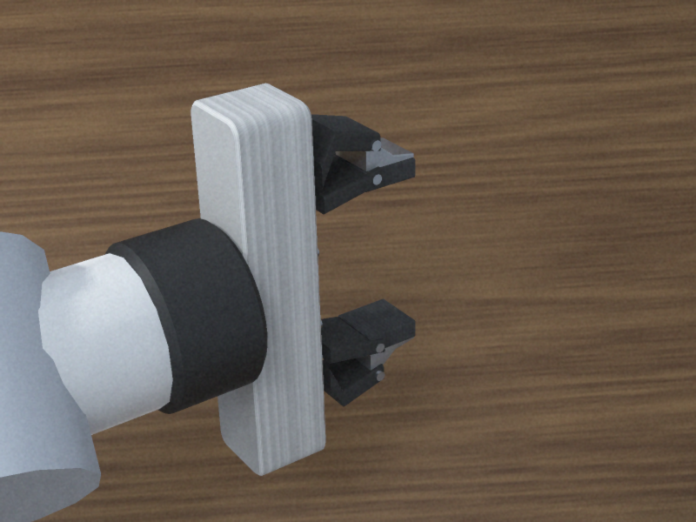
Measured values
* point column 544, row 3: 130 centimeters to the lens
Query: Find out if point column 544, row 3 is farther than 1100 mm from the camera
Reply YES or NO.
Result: YES
